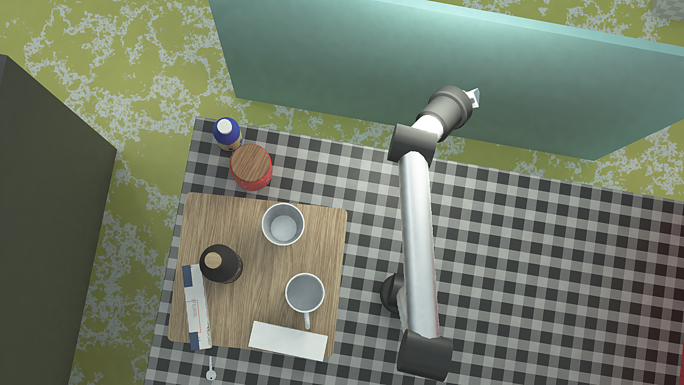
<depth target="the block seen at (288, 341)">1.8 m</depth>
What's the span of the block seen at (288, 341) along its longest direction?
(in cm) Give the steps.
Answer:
Depth = 180.0 cm (as stated)
Opposite edges: (251, 333), (325, 348)
Size in pixels = √((325 - 251)² + (348 - 333)²) = 76 px
Focal length ≈ 820 px
True size = depth × size in pixels / focal length = 180.0 × 76 / 820 = 16.7 cm
